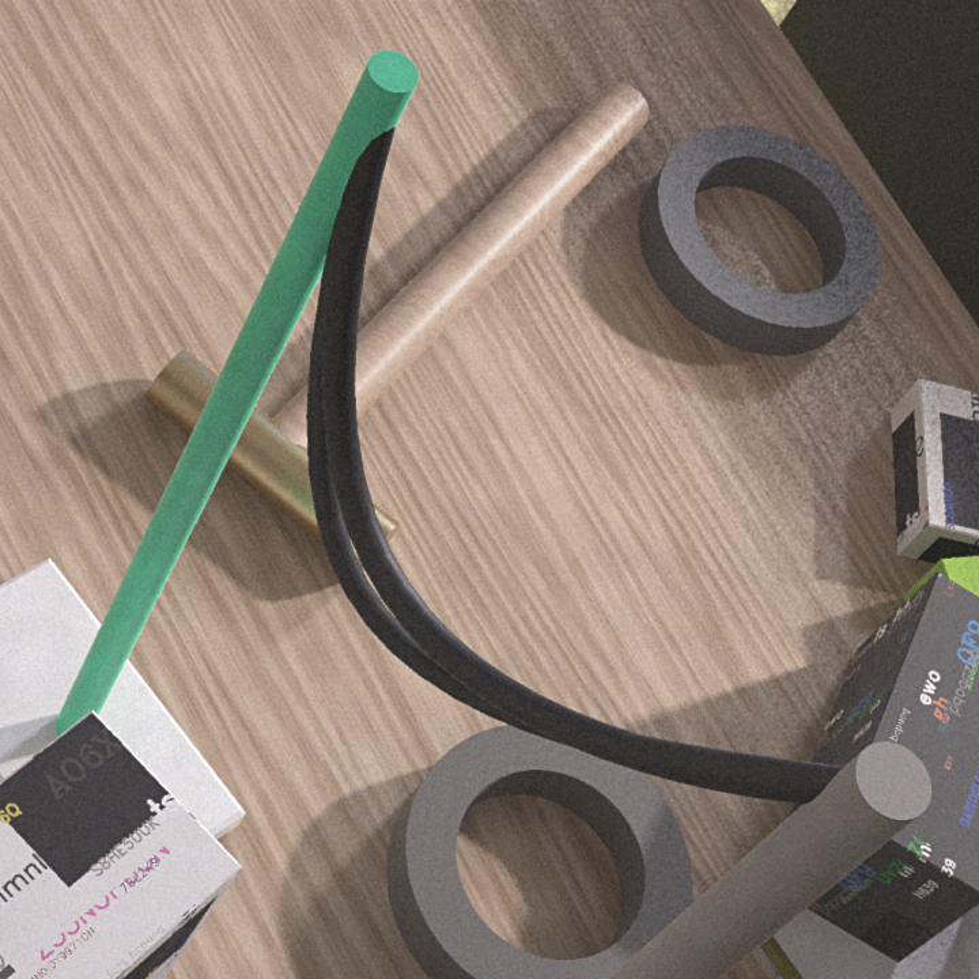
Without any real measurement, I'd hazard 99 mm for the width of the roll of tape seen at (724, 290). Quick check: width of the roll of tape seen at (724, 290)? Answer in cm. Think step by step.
Distance from the camera: about 114.2 cm
Endpoints: (662, 168), (855, 314)
Size in the image = sqrt((855 - 662)^2 + (314 - 168)^2) = 242 px
Focal length: about 2530 px
Actual size = distance from the camera * size in the image / focal length = 114.2 * 242 / 2530 = 10.9 cm
